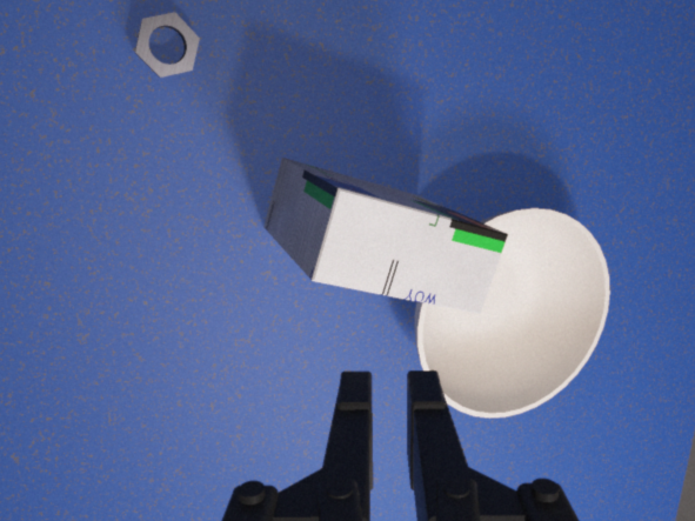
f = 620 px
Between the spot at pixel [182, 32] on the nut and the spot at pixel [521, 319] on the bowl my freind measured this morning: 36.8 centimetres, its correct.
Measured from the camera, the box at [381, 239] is 35.5 centimetres away.
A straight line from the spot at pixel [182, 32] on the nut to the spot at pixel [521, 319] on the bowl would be 36.8 centimetres long.
